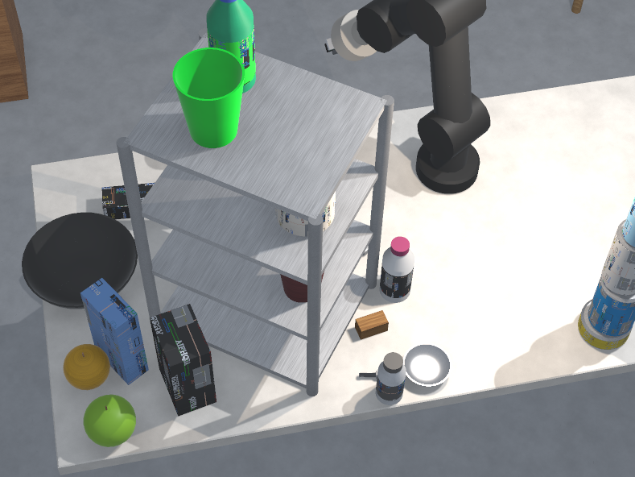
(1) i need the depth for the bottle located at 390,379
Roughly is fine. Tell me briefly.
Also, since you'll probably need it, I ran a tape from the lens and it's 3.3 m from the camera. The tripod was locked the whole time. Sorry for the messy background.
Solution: Using the given value, 3.3 m.
